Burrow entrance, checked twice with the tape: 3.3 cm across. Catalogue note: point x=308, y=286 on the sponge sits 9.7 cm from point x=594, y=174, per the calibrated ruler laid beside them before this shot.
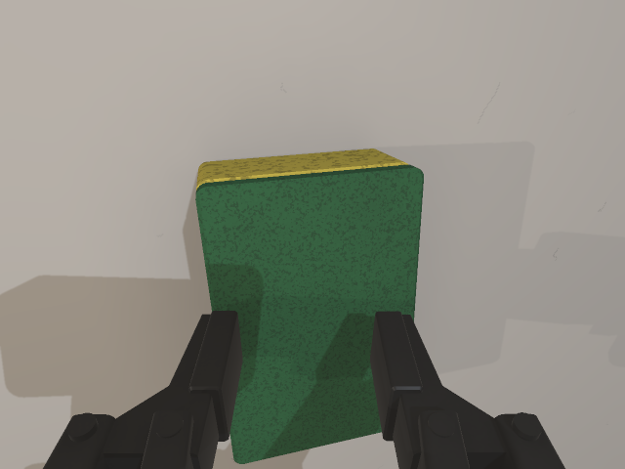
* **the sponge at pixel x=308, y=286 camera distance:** 8.3 cm
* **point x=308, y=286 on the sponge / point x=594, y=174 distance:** 9.7 cm
